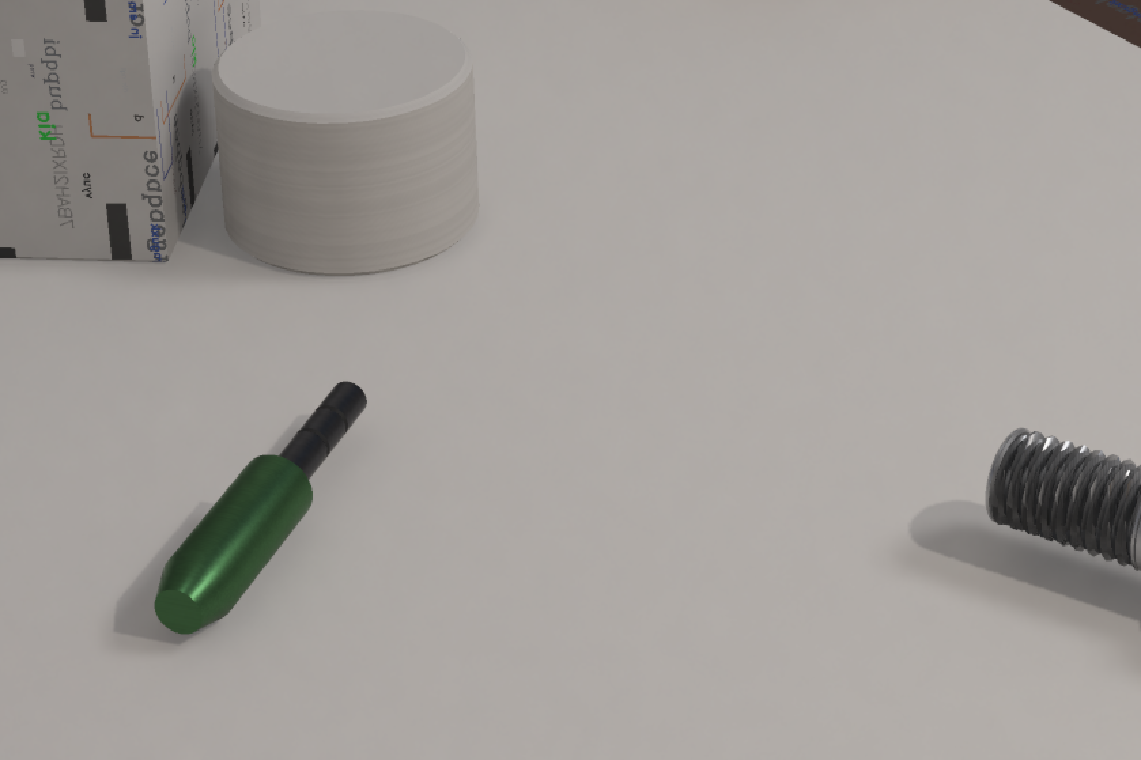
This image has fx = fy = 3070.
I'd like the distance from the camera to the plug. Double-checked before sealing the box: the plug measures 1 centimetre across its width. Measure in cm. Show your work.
Physical size = 1.0 cm (your figure)
Edges: (232, 482), (291, 530)
Size in pixels = √((291 - 232)² + (530 - 482)²) = 76 px
Depth = focal length × physical size / size in pixels = 3070 × 1.0 / 76 = 40.4 cm
